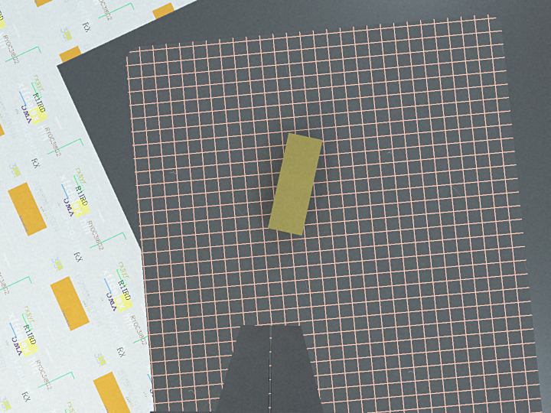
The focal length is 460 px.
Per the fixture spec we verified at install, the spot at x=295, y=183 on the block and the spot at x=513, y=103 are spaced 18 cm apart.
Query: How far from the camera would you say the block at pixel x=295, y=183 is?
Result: 32.6 cm
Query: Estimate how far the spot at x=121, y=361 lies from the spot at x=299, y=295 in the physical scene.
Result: 84.1 cm
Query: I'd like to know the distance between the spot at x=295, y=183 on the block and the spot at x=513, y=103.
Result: 18 cm
